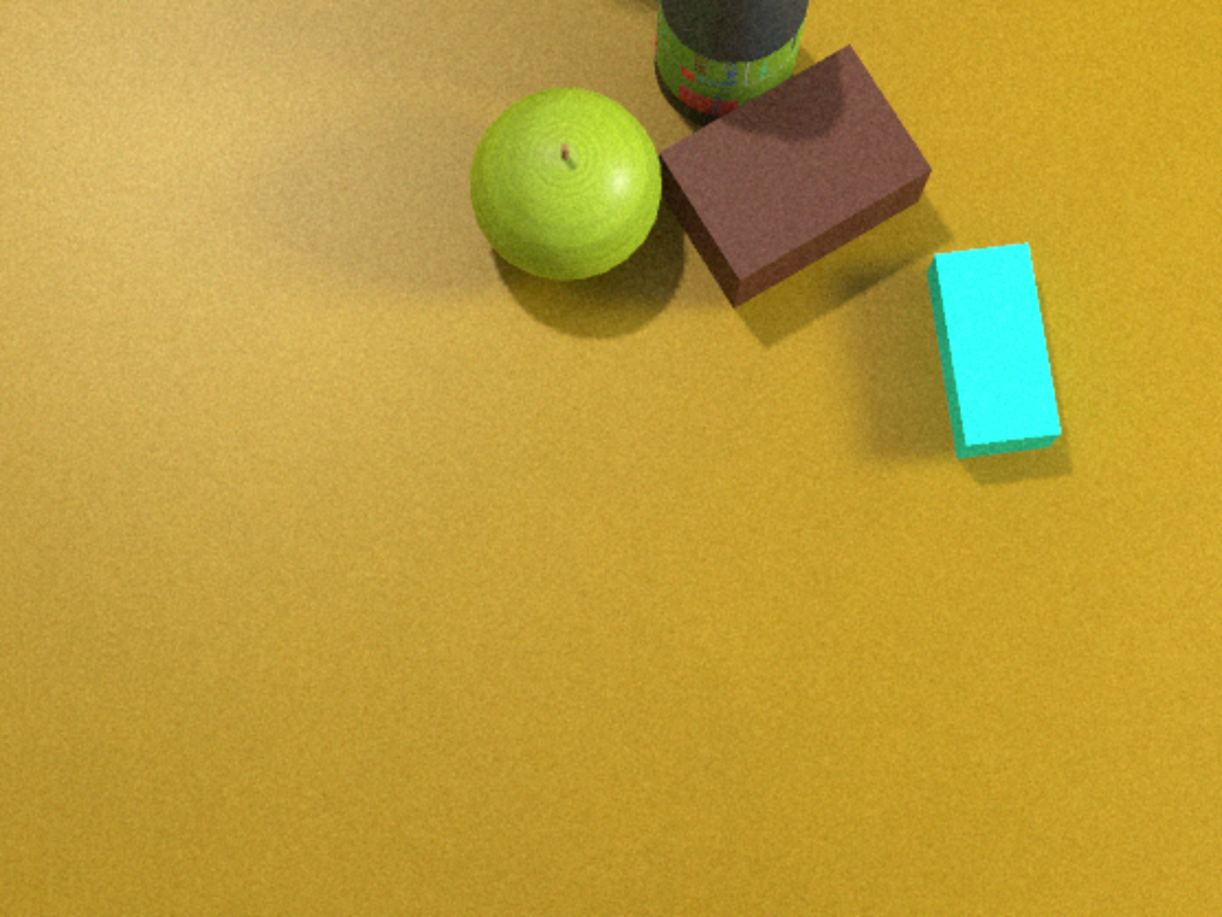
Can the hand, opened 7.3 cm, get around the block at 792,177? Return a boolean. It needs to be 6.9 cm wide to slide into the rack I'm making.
True
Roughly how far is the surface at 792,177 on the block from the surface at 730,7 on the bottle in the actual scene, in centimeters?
7.3 cm.
